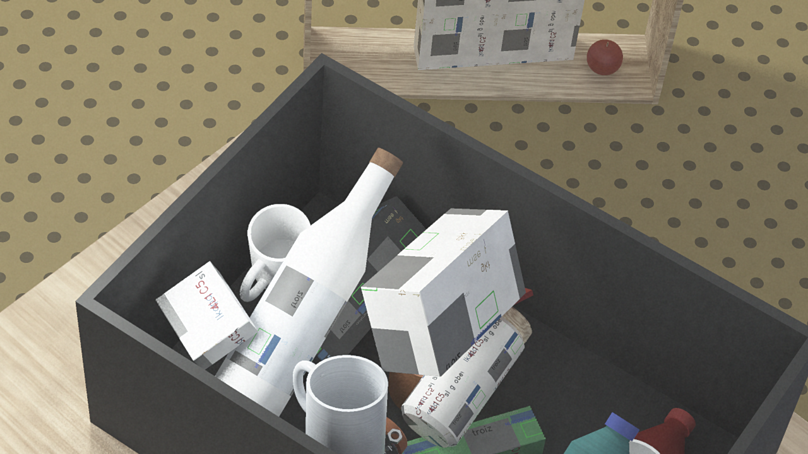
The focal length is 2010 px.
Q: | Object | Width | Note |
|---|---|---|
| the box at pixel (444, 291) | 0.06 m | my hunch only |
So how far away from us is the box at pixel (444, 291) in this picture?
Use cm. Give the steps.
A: Physical span ≈ 11.1 cm
Edge pixels: (407, 247), (483, 334)
Apparent span = sqrt((483 - 407)^2 + (334 - 247)^2) = 116 px
Depth = focal length * physical span / apparent span = 2010 * 11.1 / 116 = 192.3 cm
